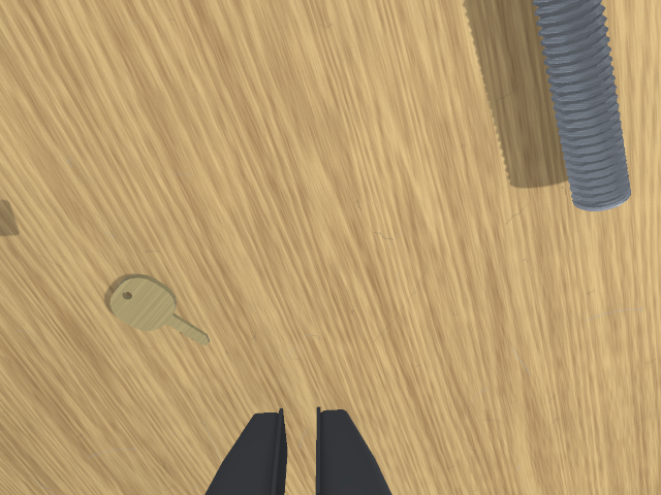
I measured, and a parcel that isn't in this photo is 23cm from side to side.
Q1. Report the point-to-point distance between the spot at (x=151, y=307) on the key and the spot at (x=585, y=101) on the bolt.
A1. 18.1cm

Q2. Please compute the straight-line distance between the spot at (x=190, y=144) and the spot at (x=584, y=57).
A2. 13.4cm

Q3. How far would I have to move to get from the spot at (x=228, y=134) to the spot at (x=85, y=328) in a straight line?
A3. 11cm

